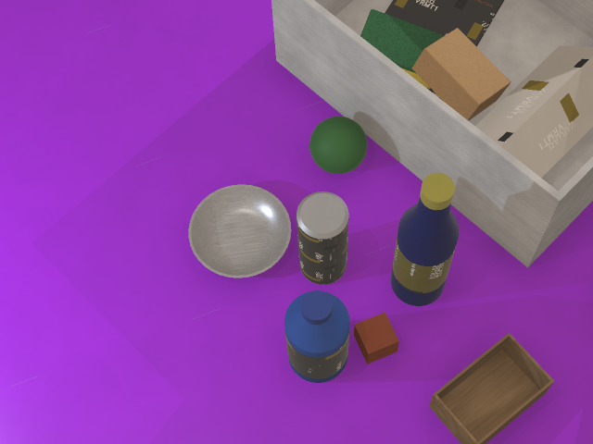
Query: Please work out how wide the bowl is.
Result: 11.4 centimeters
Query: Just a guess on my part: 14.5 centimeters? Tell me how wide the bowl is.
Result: 11.4 centimeters
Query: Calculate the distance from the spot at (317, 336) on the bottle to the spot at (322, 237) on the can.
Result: 10.2 centimeters
